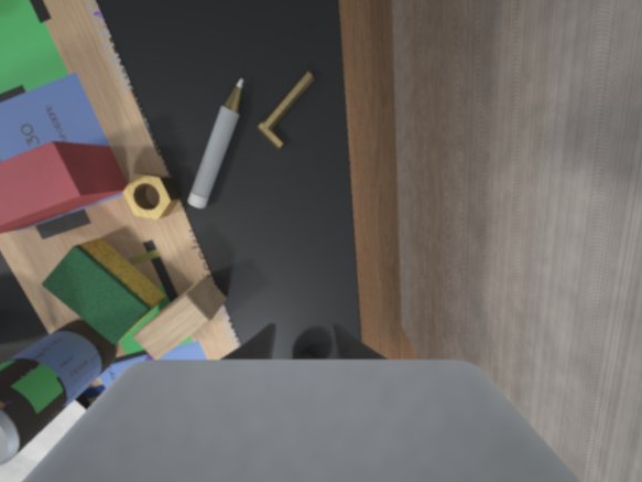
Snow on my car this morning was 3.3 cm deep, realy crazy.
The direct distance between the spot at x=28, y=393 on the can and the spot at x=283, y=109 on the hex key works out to 31.3 cm.
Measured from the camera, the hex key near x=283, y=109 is 26.7 cm away.
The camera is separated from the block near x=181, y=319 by 26.9 cm.
